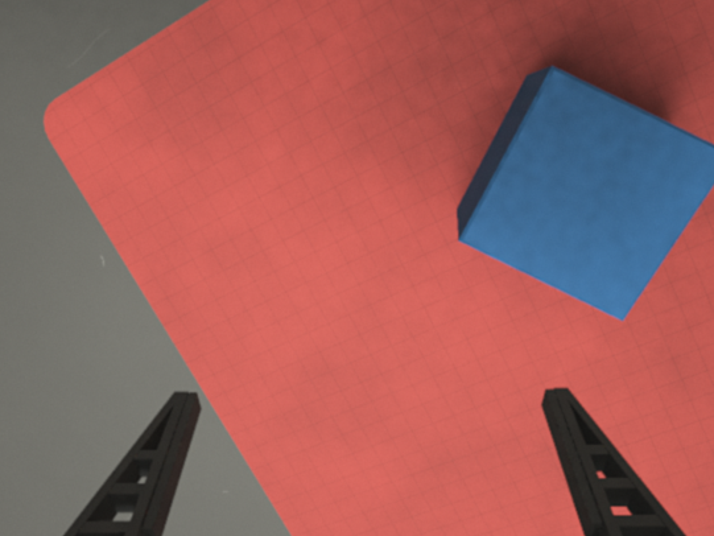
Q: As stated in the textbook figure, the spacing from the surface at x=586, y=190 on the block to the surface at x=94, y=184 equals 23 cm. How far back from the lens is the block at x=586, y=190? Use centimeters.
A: approximately 18 cm
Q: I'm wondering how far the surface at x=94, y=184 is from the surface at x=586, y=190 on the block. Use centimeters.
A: 23 cm
